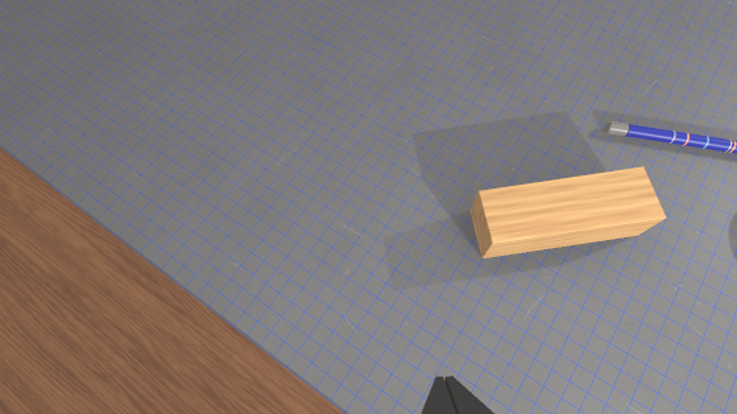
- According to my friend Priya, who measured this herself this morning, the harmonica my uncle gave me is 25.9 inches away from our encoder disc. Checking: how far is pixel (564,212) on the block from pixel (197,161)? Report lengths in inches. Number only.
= 10.9
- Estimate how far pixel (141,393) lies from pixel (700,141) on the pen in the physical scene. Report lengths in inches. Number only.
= 52
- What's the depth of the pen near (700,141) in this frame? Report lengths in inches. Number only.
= 12.3
